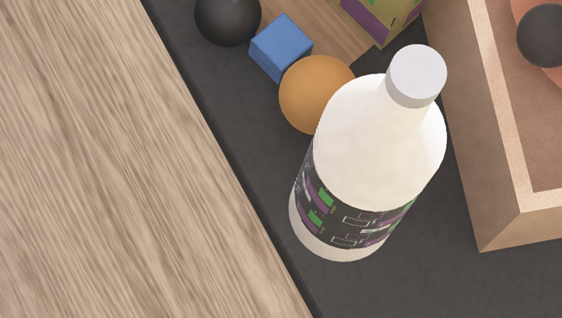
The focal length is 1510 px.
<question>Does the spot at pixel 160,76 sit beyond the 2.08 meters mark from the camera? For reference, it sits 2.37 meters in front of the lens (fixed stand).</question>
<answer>Yep</answer>
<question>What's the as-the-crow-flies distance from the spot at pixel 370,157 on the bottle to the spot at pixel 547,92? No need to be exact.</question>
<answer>0.33 meters</answer>
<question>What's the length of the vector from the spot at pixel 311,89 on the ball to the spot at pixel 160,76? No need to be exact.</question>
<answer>1.2 meters</answer>
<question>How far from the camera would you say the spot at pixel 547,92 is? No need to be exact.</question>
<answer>1.28 meters</answer>
